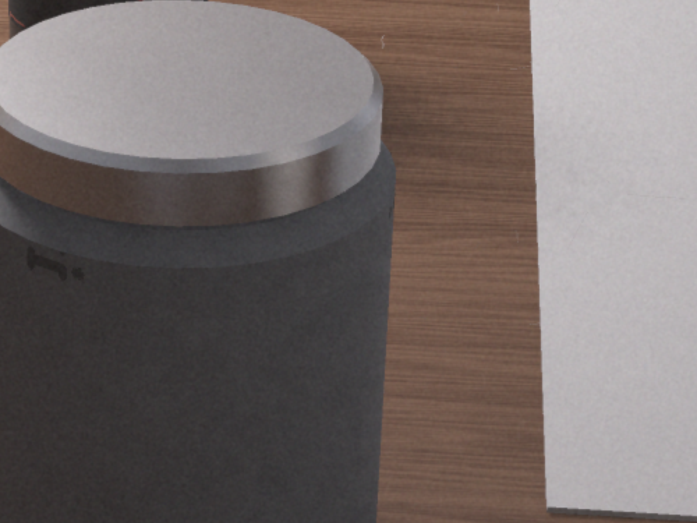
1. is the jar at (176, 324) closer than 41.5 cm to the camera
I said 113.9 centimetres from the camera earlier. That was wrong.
No
